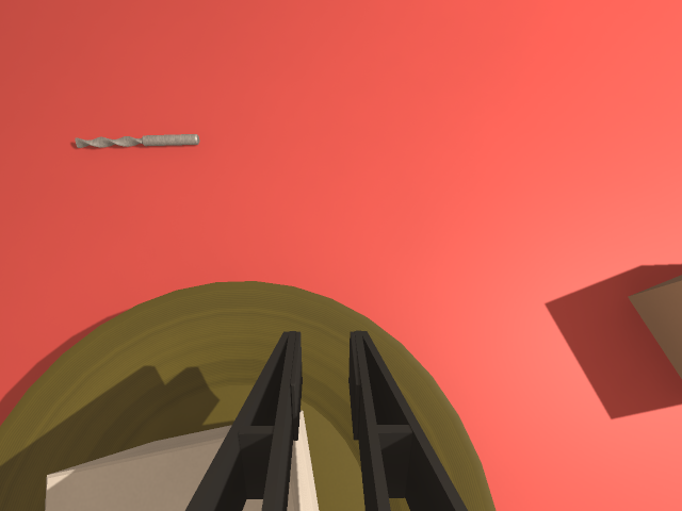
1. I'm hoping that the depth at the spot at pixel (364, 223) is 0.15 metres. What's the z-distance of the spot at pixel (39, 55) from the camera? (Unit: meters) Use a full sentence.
The spot at pixel (39, 55) is at a depth of 0.196 metres.
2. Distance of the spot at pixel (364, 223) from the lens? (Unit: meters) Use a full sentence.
The spot at pixel (364, 223) has a depth from the camera of 0.168 metres.
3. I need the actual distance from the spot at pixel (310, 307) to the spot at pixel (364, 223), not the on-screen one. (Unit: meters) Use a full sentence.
Going straight from the spot at pixel (310, 307) to the spot at pixel (364, 223) covers 0.051 metres.
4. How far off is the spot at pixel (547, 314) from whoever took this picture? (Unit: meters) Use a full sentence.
Along the camera's viewing axis, the spot at pixel (547, 314) is 0.156 metres out.
